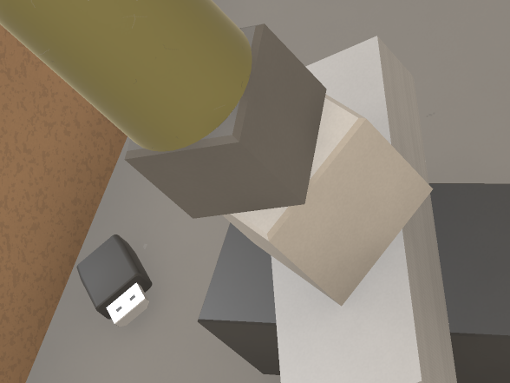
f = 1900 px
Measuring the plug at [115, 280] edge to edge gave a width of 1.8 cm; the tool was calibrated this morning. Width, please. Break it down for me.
Actual span = 1.8 cm (your figure)
So the width is 1.8 cm.
